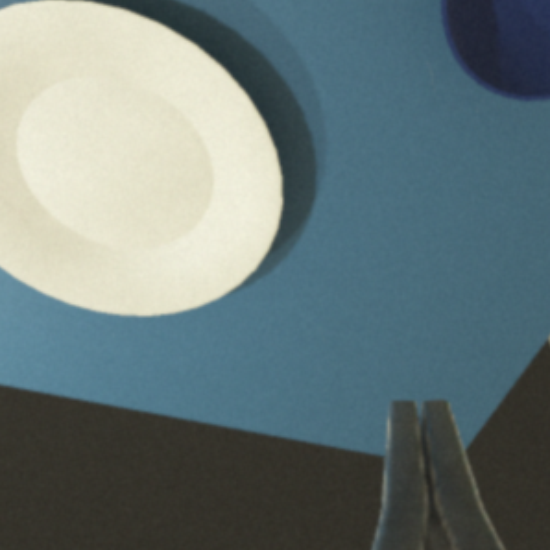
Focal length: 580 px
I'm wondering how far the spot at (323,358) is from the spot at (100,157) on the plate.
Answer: 0.25 m
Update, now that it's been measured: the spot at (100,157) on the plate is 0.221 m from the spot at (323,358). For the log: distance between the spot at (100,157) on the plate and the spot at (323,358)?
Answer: 0.221 m
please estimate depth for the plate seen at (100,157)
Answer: 0.361 m
